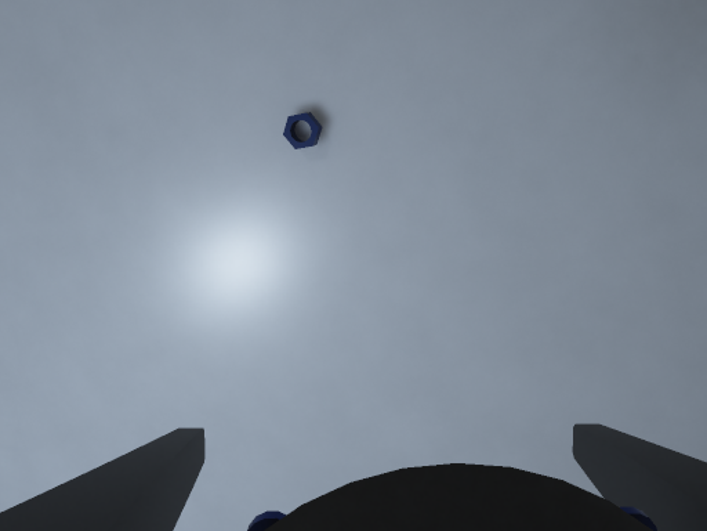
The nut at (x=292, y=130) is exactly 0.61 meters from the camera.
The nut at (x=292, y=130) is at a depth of 0.61 meters.
